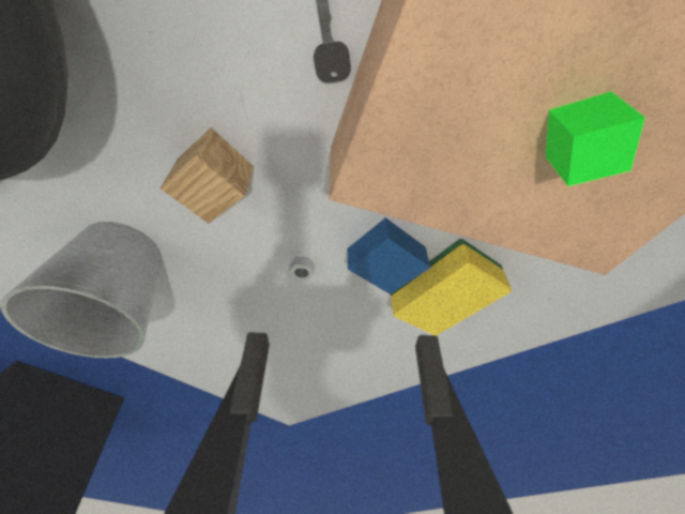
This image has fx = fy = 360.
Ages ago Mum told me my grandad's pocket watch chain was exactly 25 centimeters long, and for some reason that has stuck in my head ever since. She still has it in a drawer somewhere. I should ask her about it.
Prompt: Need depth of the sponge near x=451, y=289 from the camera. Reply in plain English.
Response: It's 29.5 centimeters away.

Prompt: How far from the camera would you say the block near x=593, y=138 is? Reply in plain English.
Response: The depth is 14.4 centimeters.

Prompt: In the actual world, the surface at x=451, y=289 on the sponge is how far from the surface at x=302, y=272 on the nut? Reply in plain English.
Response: roughly 12.7 centimeters

